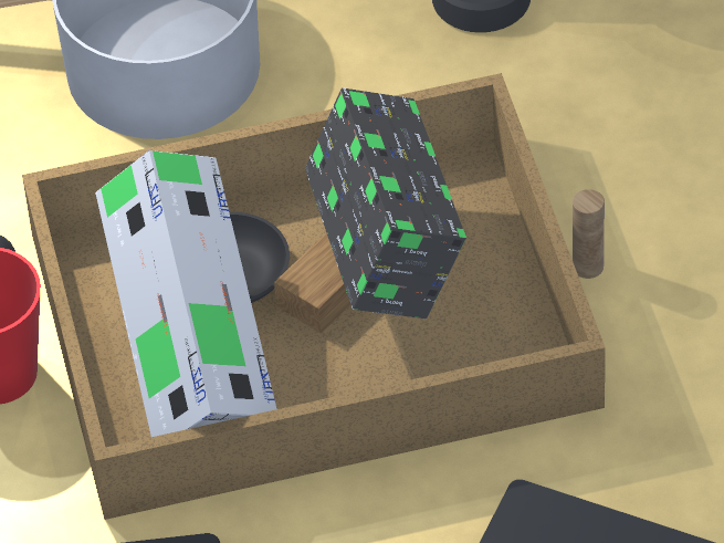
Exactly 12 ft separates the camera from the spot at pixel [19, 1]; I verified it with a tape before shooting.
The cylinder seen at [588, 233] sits 8.3 ft from the camera.
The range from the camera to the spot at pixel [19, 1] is 12 ft.
